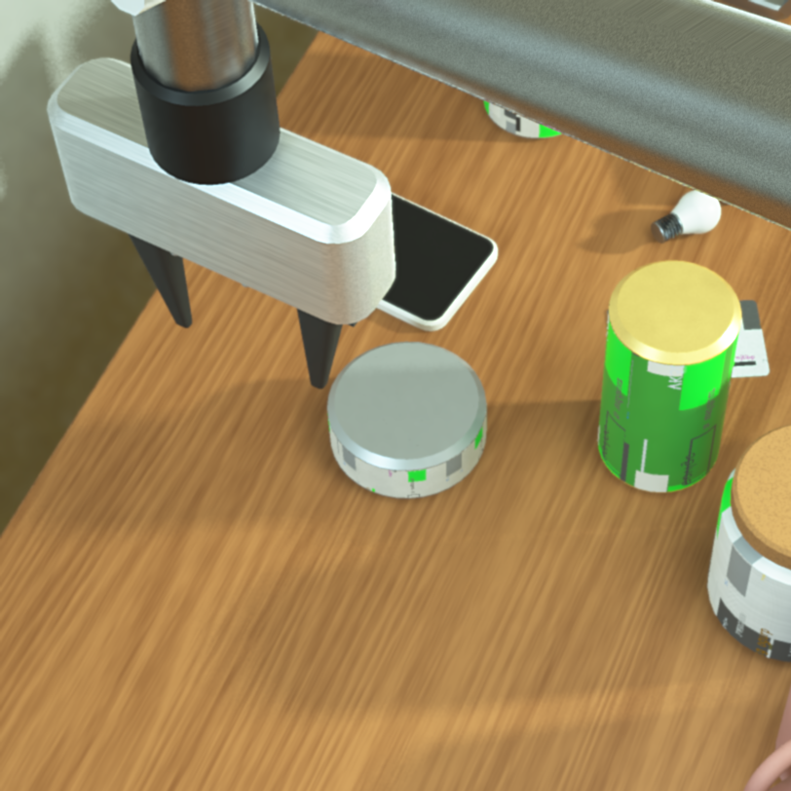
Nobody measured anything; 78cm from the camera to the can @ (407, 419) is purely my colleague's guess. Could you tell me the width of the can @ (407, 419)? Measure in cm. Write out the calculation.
Distance from the camera ≈ 107.5 cm
Edge pixels: (328, 420), (485, 420)
Apparent size = 485 - 328 = 157 px
Focal length ≈ 2020 px
Physical size = distance from the camera · apparent size / focal length = 107.5 · 157 / 2020 = 8.4 cm
